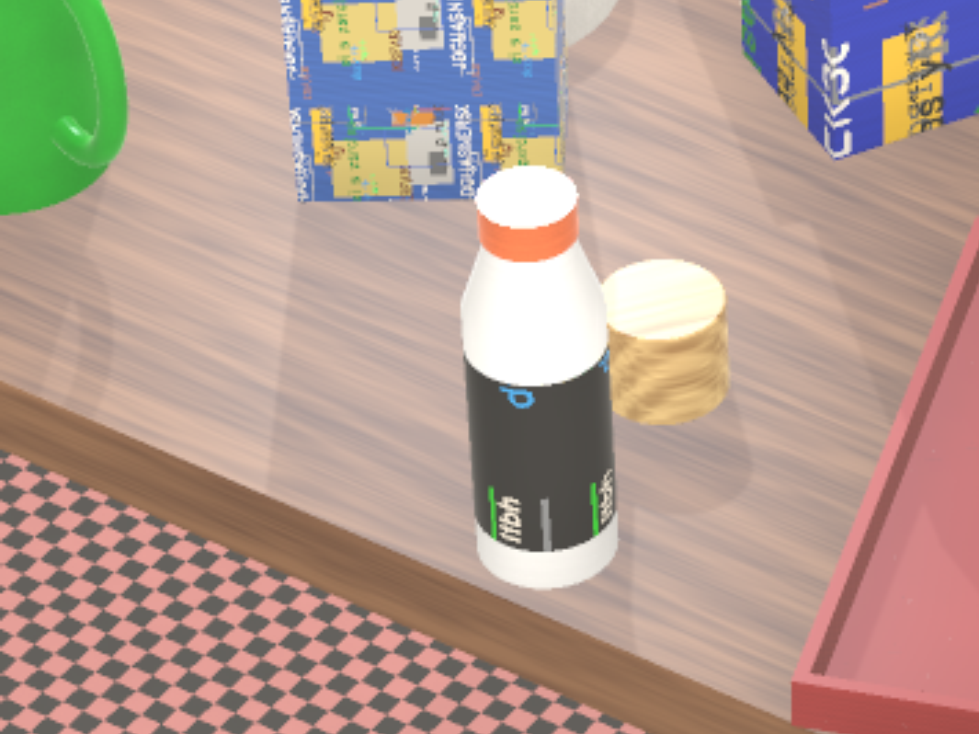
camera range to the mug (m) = 2.13
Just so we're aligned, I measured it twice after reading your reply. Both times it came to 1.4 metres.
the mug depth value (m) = 1.4
